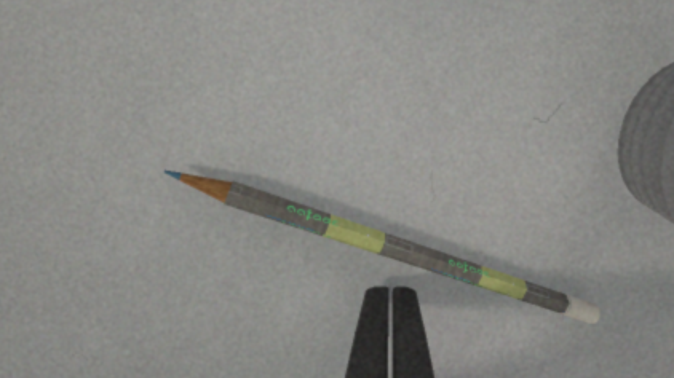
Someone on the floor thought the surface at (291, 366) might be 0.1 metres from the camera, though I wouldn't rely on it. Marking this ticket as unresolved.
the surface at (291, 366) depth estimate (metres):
0.15
